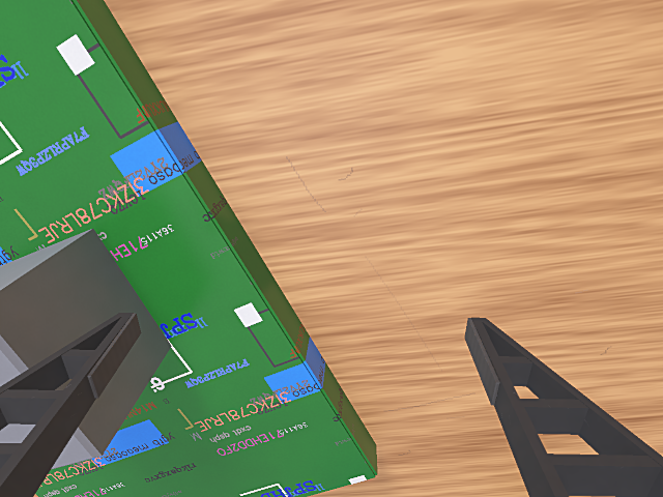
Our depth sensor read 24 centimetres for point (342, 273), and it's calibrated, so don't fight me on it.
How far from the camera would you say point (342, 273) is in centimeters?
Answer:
24 centimetres.
